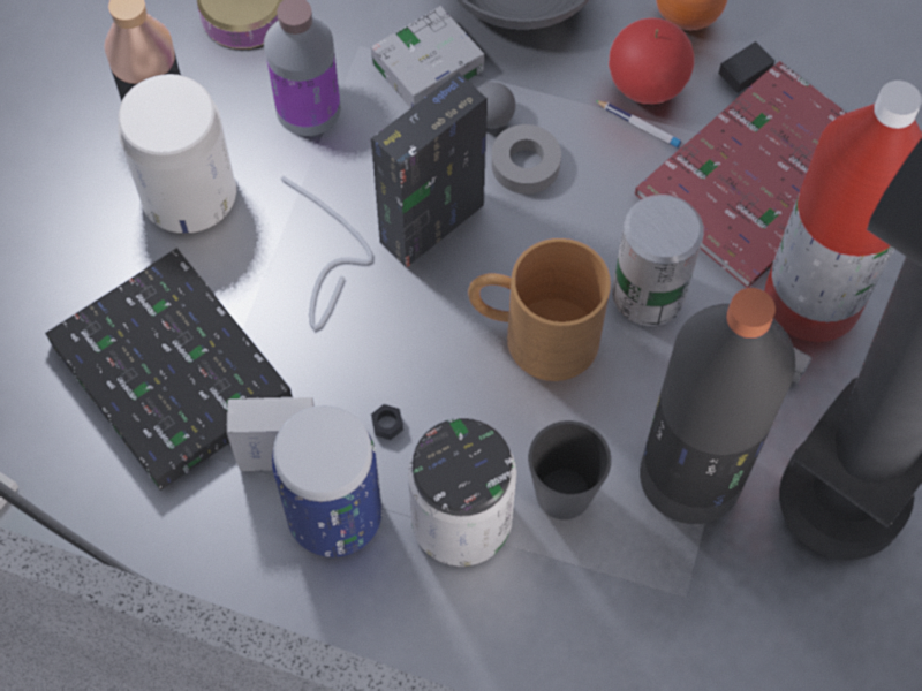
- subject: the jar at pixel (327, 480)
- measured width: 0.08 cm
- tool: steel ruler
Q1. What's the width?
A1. That 0.08 cm doesn't fit this picture. I'd estimate 0.08 m.

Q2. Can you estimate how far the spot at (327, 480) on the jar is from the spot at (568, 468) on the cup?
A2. 0.24 m

